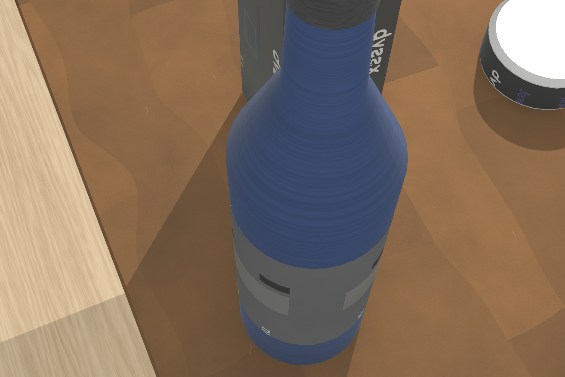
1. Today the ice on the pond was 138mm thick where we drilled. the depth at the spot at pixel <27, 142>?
1308mm
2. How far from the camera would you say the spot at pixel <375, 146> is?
311mm
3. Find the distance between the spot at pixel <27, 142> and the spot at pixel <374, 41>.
956mm
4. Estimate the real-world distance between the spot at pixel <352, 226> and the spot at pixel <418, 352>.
195mm
